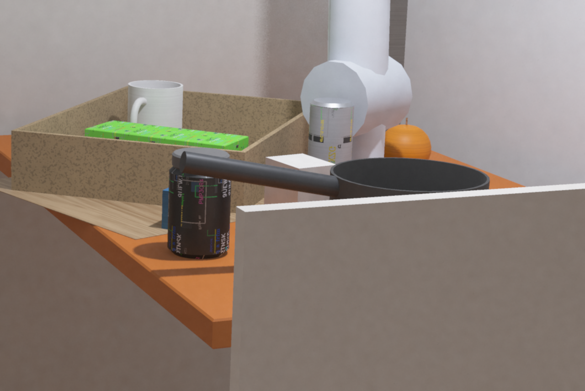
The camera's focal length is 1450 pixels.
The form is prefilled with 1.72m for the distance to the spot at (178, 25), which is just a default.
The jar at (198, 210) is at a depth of 1.52m.
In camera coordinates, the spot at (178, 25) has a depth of 2.28m.
